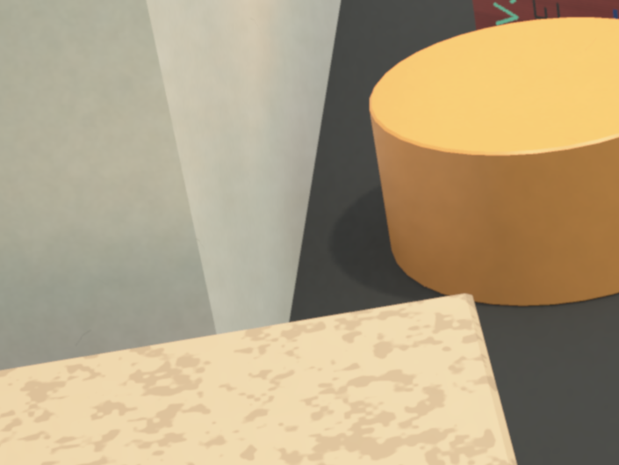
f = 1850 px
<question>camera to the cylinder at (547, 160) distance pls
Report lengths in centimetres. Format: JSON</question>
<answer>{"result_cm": 26.5}</answer>
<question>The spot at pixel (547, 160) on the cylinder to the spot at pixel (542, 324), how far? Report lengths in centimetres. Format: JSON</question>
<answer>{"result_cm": 2.5}</answer>
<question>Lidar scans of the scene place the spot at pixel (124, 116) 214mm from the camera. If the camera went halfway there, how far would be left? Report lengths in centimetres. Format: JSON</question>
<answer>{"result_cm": 10.7}</answer>
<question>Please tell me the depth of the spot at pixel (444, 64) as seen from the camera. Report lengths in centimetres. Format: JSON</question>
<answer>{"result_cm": 30}</answer>
